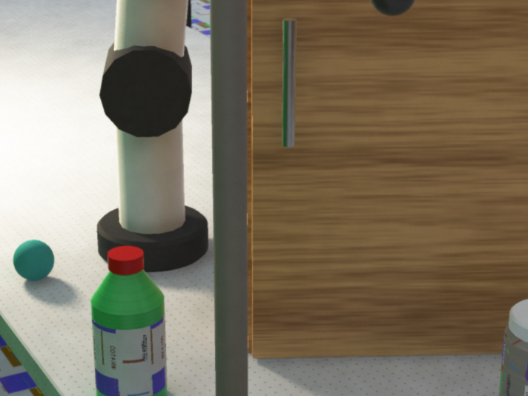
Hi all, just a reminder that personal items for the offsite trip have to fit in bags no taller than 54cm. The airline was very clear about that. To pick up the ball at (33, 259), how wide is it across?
4.2cm

